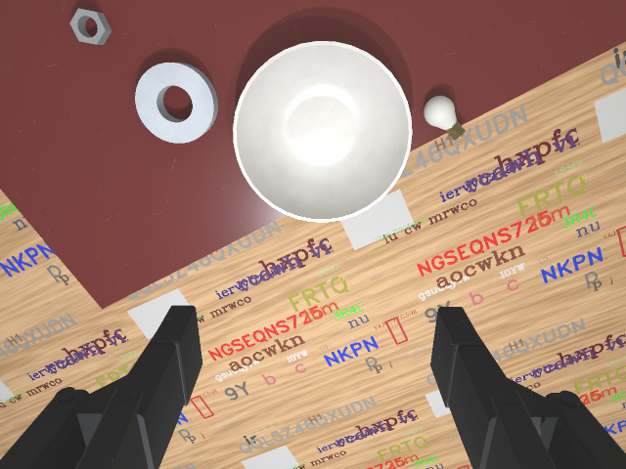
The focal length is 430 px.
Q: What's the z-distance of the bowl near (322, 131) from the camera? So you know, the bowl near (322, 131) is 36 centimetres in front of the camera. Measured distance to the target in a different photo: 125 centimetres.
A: 36 centimetres
